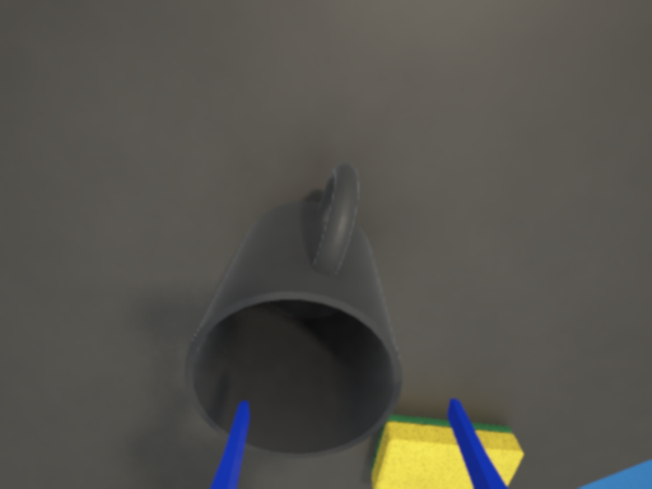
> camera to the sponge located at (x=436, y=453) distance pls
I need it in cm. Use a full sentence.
The camera sees the sponge located at (x=436, y=453) at a depth of 27.5 cm.
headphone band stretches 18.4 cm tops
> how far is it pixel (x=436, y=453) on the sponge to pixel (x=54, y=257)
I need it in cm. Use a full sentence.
The distance from pixel (x=436, y=453) on the sponge to pixel (x=54, y=257) is 29.4 cm.
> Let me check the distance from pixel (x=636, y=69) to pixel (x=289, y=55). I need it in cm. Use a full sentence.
Pixel (x=636, y=69) and pixel (x=289, y=55) are 17.8 cm apart.
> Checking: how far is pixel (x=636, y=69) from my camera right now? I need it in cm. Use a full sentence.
Pixel (x=636, y=69) sits 19.4 cm from the camera.
